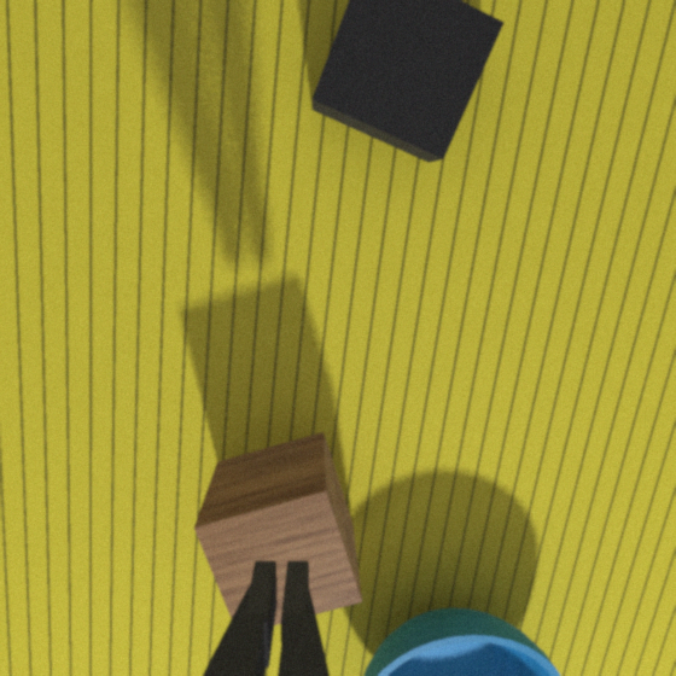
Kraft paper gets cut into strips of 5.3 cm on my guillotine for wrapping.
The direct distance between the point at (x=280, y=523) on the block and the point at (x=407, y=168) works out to 12.5 cm.
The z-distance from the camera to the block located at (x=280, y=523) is 17.2 cm.
